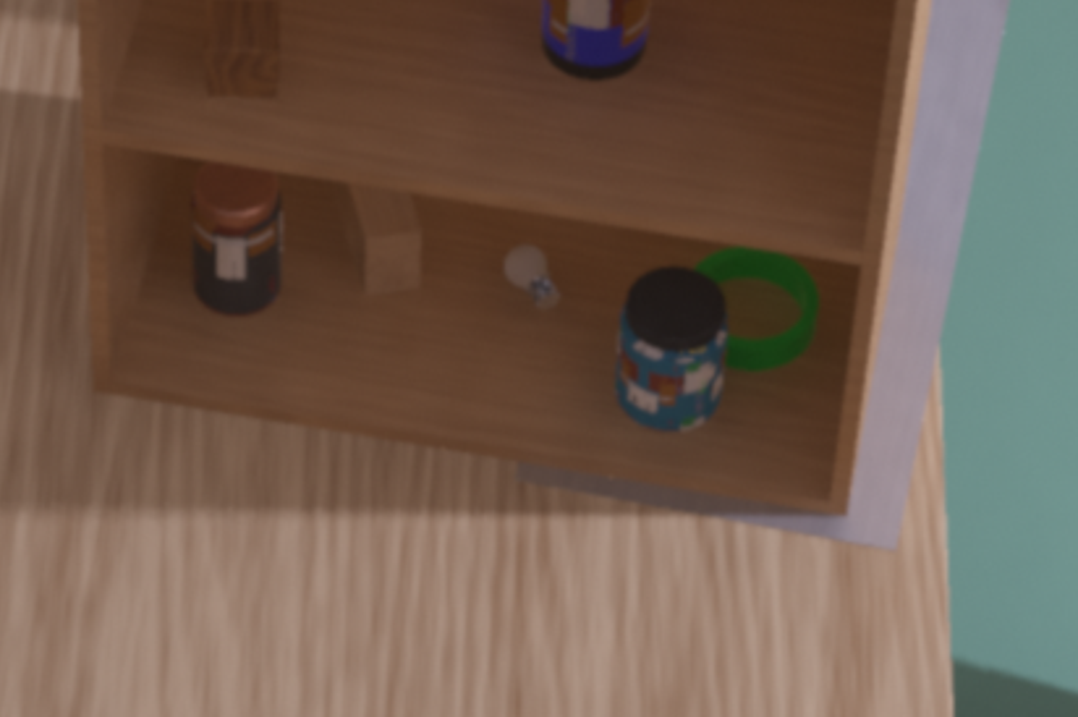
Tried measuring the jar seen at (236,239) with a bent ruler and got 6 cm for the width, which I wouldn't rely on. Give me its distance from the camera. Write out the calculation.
Real size: about 6.1 cm
Opposite edges: (192, 238), (281, 238)
Size in the image = 281 - 192 = 89 px
Focal length: about 5290 px
Depth = focal length * real size / size in the image = 5290 * 6.1 / 89 = 362.6 cm
